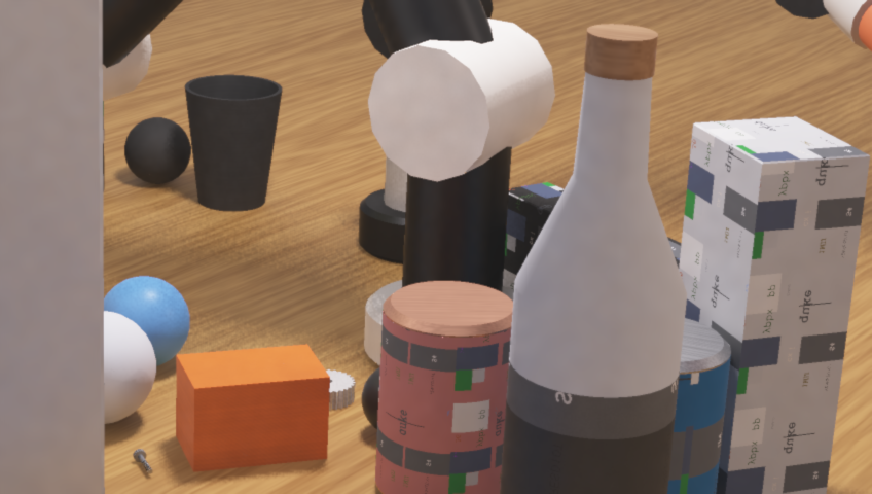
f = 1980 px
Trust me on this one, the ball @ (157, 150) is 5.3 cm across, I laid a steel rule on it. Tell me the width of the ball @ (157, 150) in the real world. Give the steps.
Actual size: about 5.3 cm (given)
No estimate is needed, so the answer is 5.3 cm.
